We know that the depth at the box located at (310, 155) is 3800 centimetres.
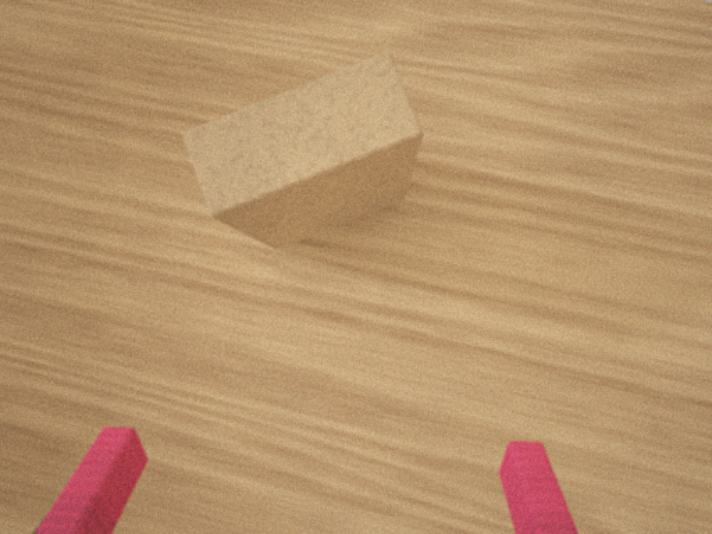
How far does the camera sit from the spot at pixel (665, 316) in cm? approximately 22.7 centimetres
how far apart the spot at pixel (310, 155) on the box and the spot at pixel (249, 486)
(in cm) approximately 18.7 centimetres
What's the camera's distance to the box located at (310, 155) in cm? I think there's been a mix-up: it looks like 14.4 centimetres, not 3800 centimetres.
